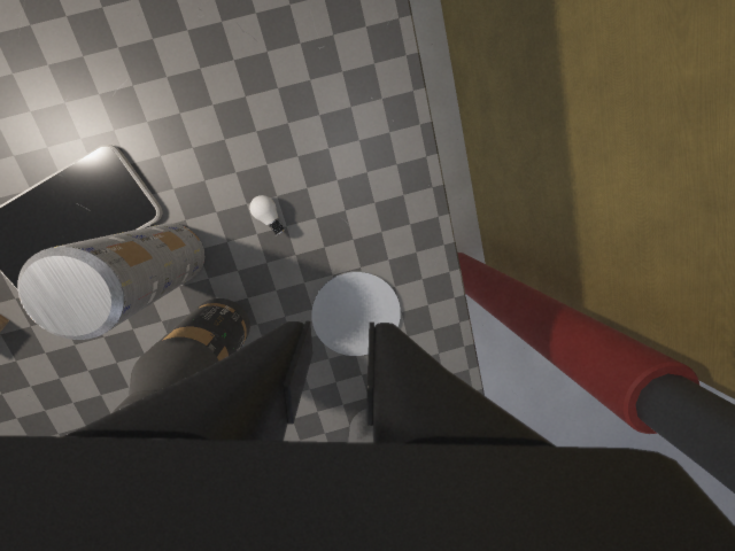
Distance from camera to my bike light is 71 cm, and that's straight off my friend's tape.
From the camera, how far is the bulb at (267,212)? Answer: 29.5 cm
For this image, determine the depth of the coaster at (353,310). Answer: 34 cm
